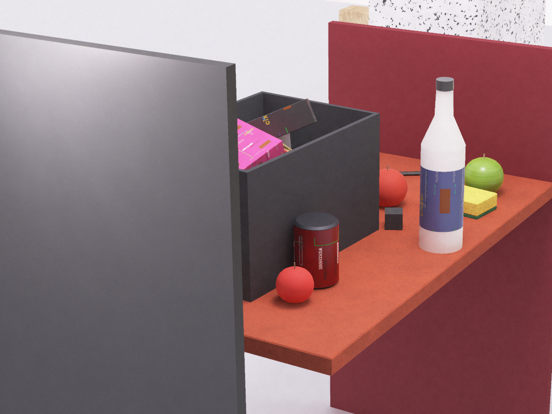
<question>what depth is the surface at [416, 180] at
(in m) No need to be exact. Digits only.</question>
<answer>2.7</answer>
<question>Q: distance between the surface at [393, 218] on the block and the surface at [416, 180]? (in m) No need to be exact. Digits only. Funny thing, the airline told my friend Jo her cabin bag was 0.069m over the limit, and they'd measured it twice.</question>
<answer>0.3</answer>
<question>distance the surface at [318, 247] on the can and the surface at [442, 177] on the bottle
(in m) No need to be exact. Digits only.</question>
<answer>0.3</answer>
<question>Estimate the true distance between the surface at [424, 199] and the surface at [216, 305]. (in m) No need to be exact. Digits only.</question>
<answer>0.7</answer>
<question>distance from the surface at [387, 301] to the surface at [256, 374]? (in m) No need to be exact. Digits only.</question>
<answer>1.2</answer>
